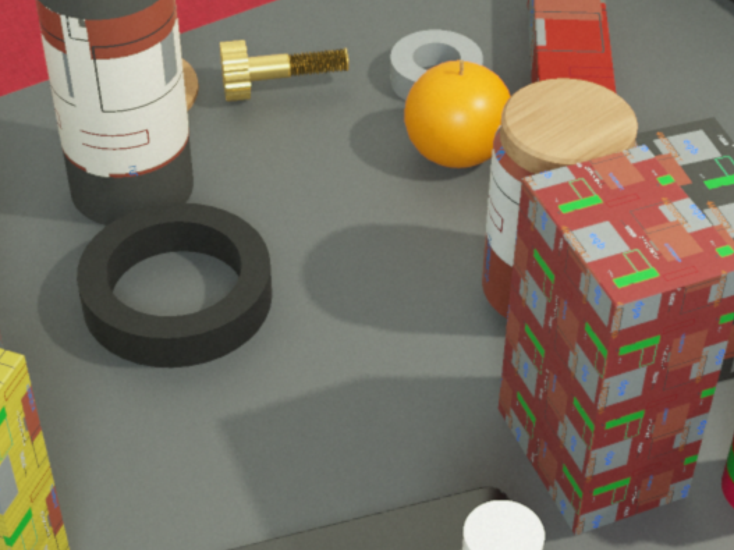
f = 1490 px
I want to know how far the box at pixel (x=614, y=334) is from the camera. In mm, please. 635
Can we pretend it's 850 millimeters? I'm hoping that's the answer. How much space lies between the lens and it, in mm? 635
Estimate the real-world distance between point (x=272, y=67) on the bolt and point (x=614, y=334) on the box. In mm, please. 406
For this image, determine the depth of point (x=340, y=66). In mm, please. 977
